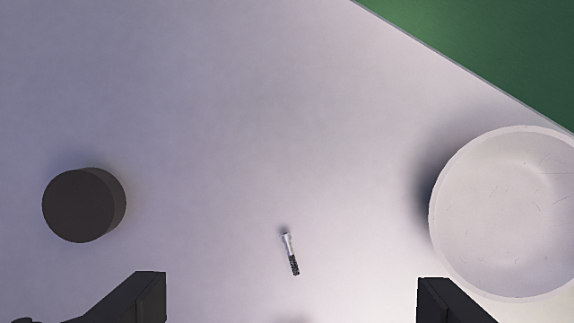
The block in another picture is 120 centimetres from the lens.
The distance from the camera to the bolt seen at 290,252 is 23 centimetres.
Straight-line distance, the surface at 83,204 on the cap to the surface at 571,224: 26 centimetres.
